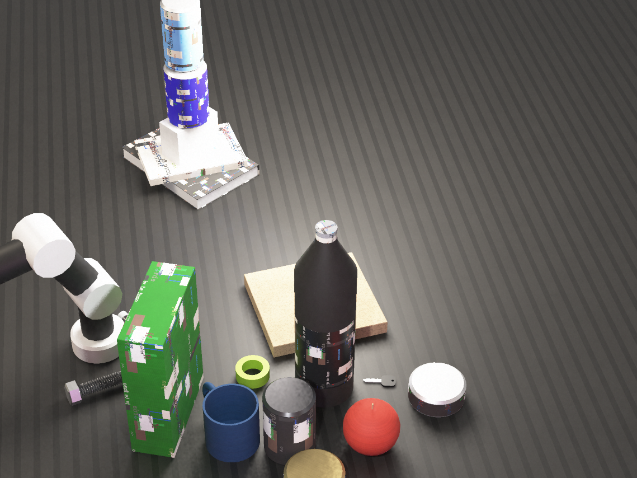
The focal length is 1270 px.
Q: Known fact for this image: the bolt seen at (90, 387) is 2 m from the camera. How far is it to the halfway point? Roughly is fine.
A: 1 m
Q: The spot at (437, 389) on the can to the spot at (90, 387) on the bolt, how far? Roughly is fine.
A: roughly 0.5 m
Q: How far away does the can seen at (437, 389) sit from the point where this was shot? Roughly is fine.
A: roughly 2 m
